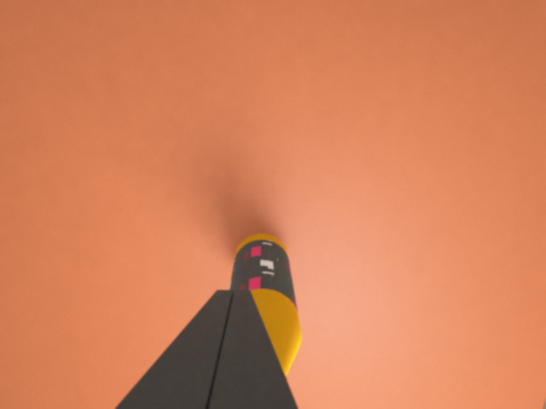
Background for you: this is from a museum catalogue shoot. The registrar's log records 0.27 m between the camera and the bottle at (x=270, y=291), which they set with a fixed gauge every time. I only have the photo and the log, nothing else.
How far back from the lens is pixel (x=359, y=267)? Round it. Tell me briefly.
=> Pixel (x=359, y=267) is at a depth of 0.4 m.
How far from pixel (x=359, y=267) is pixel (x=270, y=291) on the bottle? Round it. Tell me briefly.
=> From pixel (x=270, y=291) on the bottle to pixel (x=359, y=267) it is 0.17 m.
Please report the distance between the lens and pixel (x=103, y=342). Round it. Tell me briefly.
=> Seen from the camera, pixel (x=103, y=342) lies at a depth of 0.42 m.
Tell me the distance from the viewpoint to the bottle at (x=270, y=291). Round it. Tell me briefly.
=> Measured from the camera, the bottle at (x=270, y=291) is 0.27 m away.
